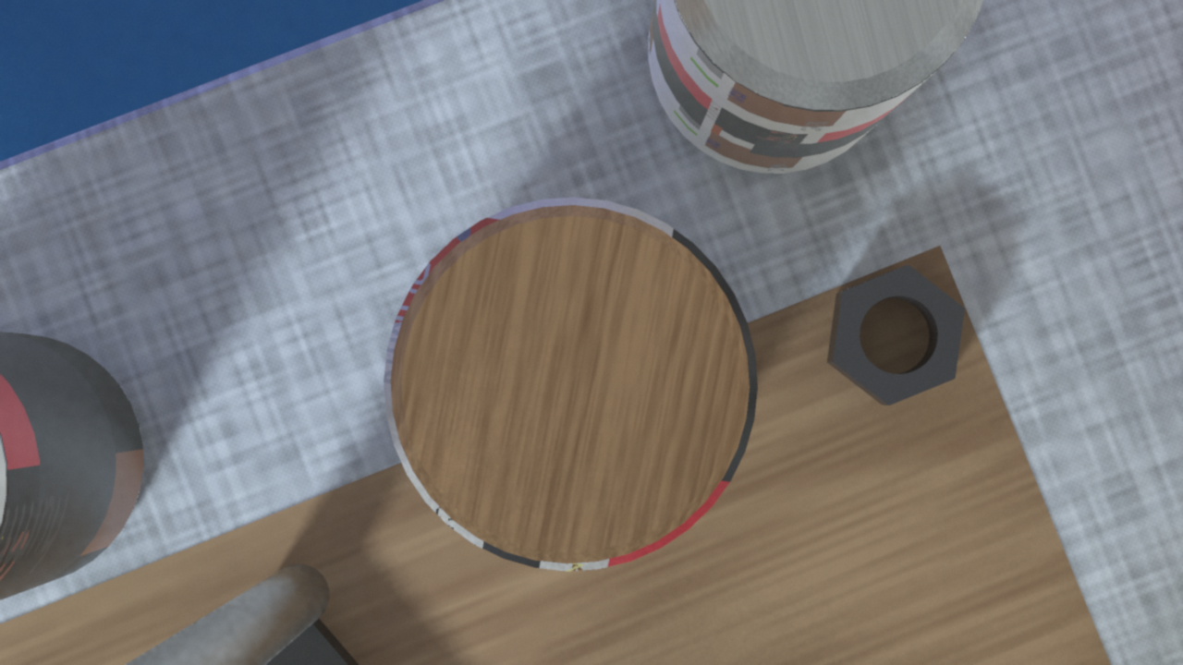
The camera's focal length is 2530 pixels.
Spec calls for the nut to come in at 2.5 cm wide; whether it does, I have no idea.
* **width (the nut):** 3 cm
